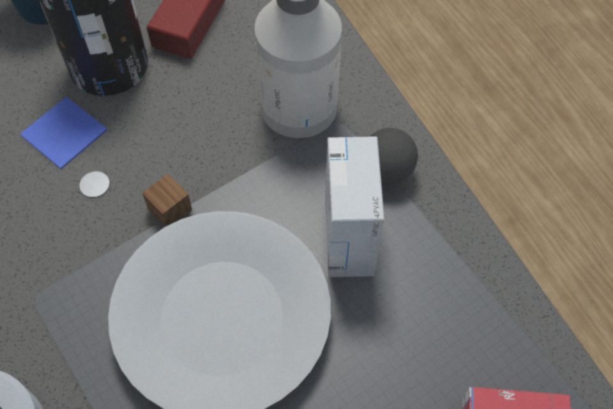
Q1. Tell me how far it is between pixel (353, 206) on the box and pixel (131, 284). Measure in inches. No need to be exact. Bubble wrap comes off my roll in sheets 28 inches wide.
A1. roughly 7 inches

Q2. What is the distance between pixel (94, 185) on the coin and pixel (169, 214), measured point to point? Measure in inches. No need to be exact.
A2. roughly 3 inches

